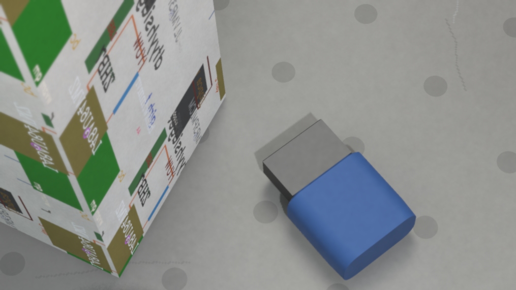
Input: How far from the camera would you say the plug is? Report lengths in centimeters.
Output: 33.4
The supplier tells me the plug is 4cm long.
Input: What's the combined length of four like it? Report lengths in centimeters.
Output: 16
